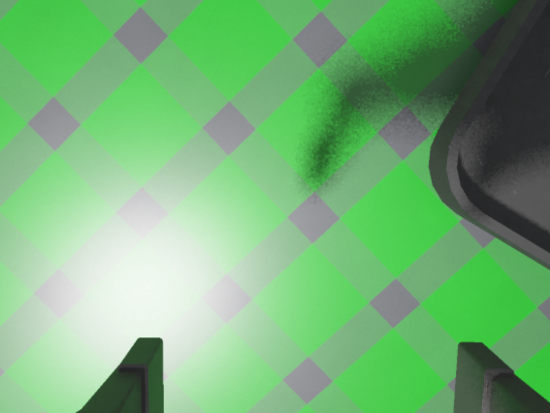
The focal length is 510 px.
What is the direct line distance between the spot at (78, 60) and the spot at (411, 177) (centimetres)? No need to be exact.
17 centimeters.

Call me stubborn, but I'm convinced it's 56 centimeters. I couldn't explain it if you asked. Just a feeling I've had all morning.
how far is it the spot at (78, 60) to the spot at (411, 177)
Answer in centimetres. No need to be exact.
17 centimeters.

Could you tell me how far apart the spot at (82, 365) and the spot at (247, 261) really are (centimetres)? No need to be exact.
10 centimeters.

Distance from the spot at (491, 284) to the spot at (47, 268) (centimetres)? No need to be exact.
22 centimeters.

